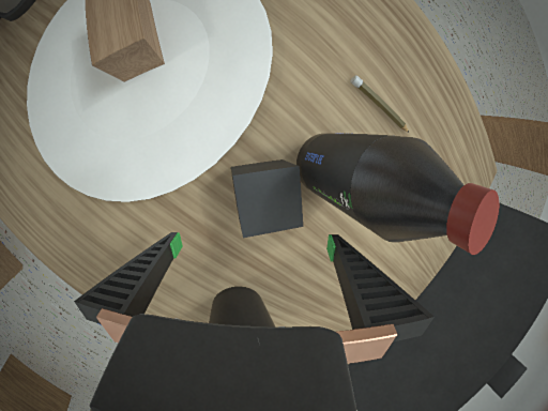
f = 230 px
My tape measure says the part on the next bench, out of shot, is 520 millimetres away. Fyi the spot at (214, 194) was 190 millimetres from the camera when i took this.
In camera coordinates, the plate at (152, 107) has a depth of 154 millimetres.
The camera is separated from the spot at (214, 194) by 190 millimetres.
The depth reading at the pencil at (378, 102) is 189 millimetres.
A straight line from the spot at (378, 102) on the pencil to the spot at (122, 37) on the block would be 214 millimetres long.
